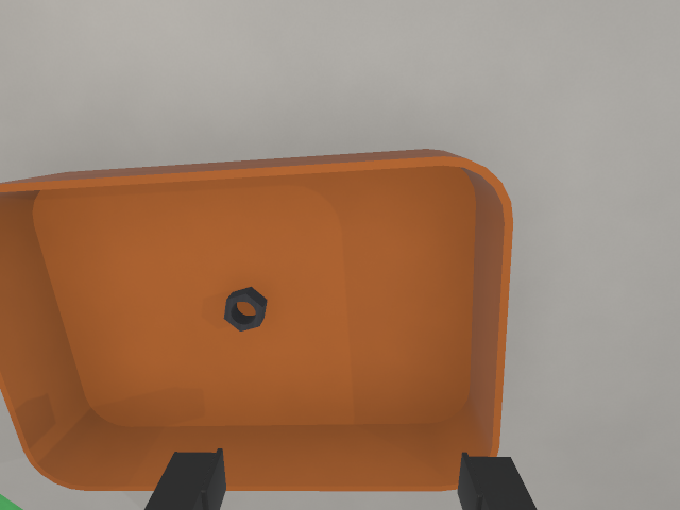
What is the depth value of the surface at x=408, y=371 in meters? 0.19 m
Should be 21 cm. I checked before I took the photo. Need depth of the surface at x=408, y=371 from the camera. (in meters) 0.21 m
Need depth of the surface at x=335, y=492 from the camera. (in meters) 0.242 m
